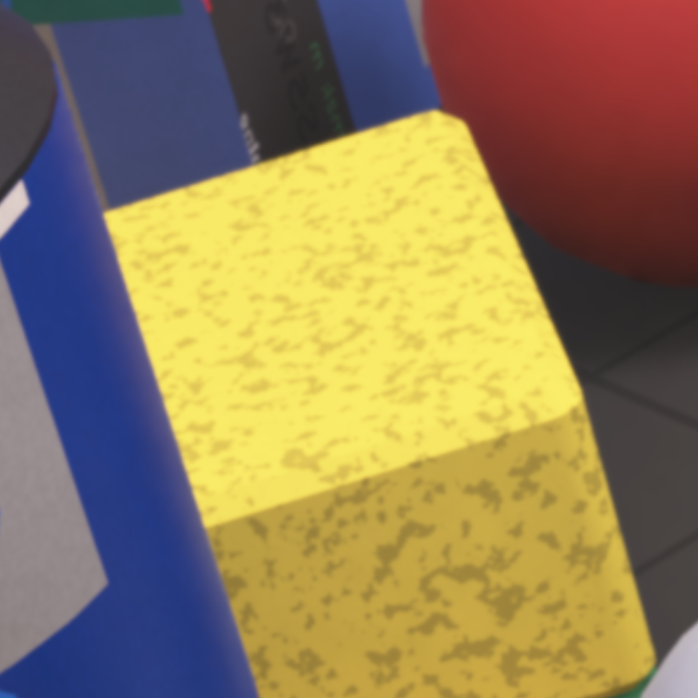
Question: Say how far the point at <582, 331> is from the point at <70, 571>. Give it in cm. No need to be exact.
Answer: 18

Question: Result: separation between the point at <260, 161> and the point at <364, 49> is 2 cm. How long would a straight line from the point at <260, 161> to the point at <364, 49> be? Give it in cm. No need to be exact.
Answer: 2

